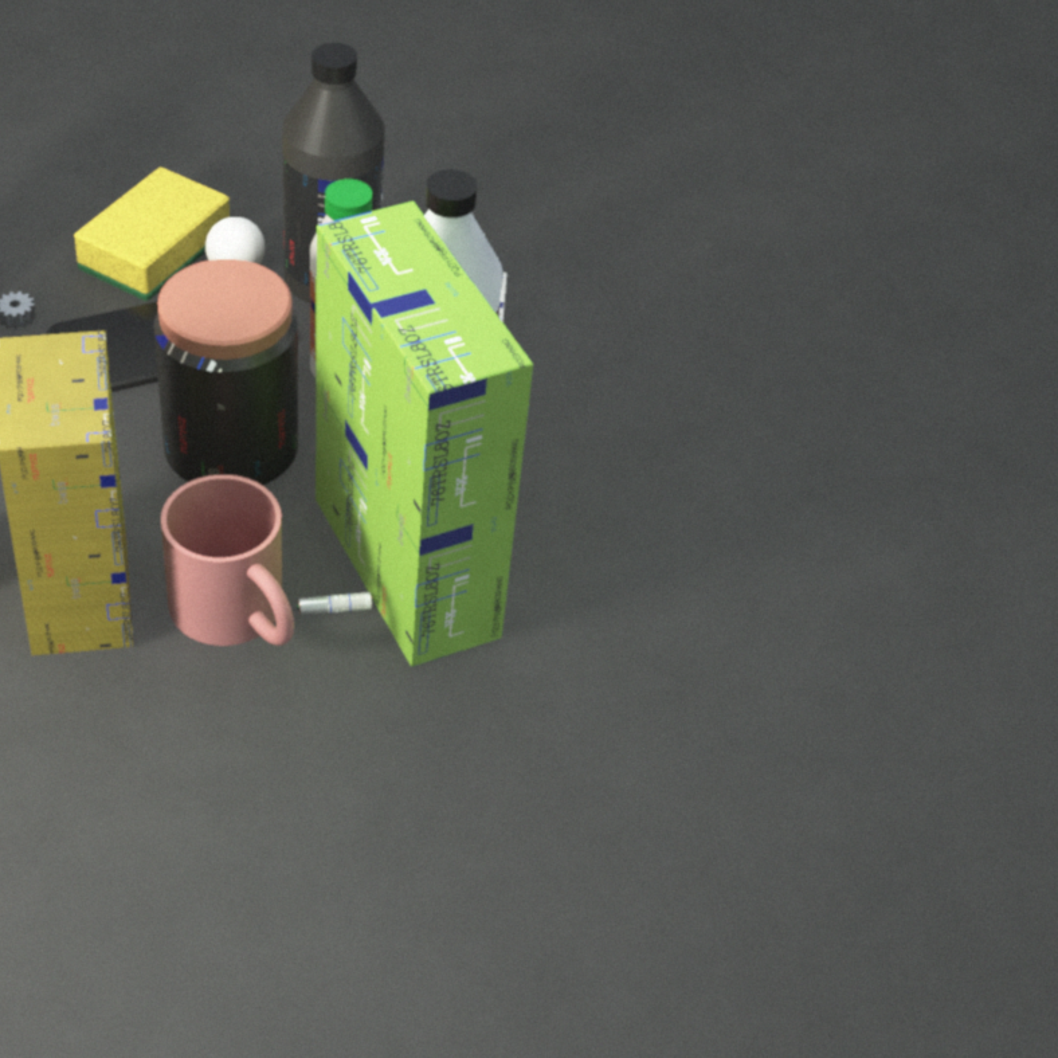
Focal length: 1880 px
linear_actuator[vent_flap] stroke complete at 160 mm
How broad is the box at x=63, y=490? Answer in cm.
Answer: 6.2 centimetres.
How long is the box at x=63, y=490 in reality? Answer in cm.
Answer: 19.1 centimetres.
